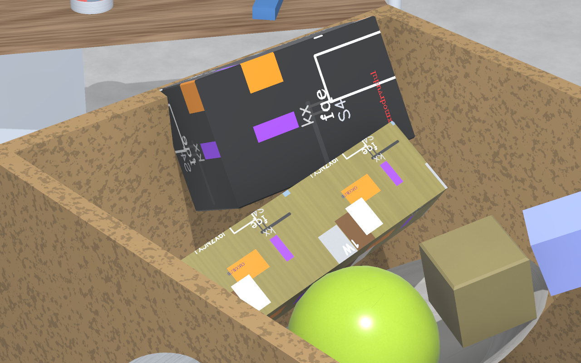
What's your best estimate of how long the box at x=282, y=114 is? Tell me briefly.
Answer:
About 5.2 in, I think.
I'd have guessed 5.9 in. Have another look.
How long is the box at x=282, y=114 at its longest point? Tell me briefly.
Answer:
Maybe 5.2 in.
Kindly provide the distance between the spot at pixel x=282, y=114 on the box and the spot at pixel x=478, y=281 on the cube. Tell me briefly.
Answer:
Close to 5.9 in.
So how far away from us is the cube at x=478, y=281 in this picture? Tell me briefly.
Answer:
The depth is 33.4 in.
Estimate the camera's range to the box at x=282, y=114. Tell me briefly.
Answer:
Maybe 36.2 in.
